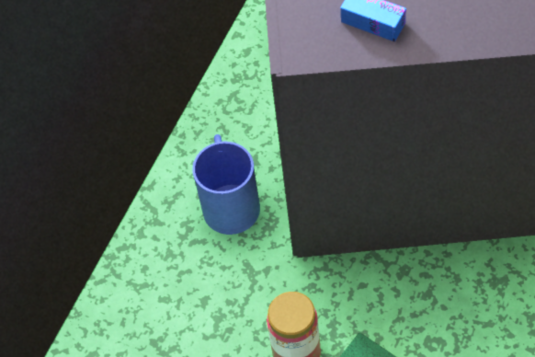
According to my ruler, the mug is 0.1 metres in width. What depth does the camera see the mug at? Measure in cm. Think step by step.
Physical span = 10.0 cm (from the question)
Endpoints: (196, 189), (254, 179)
Apparent span = √((254 − 196)² + (189 − 179)²) = 59 px
Focal length ≈ 1220 px
Distance = focal length × physical span / apparent span = 1220 × 10.0 / 59 = 206.8 cm
